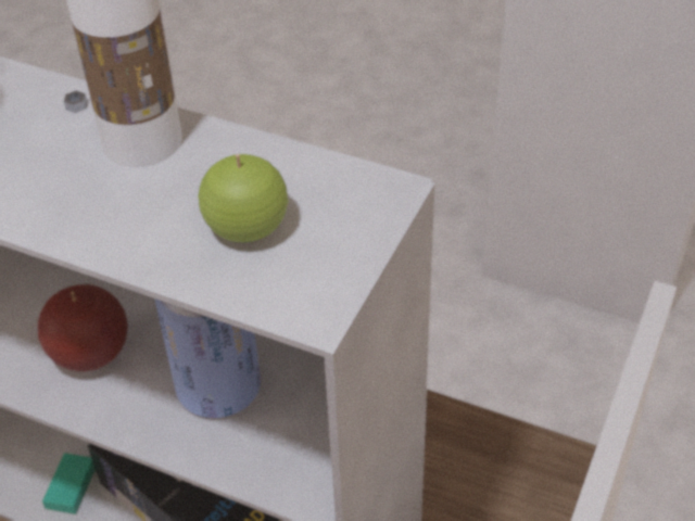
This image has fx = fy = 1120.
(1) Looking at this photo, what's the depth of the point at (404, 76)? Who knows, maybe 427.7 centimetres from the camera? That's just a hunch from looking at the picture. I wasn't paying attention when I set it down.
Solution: Around 308.2 centimetres
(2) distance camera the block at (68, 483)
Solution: Around 115.3 centimetres
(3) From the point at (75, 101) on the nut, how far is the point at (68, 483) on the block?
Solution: Around 45.9 centimetres
